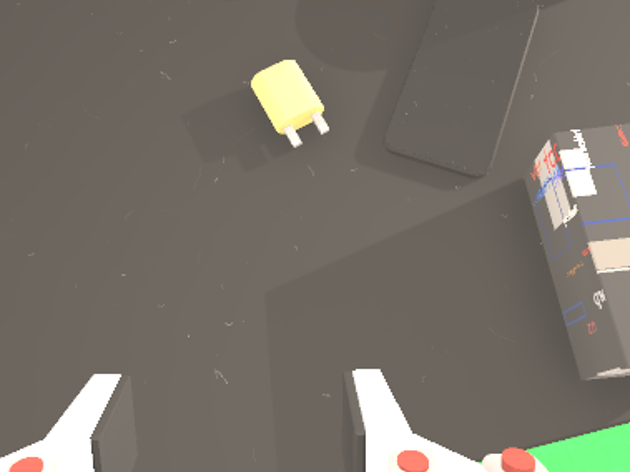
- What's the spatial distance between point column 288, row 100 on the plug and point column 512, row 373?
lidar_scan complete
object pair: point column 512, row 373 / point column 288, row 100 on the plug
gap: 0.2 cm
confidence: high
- About 22.8 cm, going by the photo. Is 0.2 cm a typo?
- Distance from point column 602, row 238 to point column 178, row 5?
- 36 cm
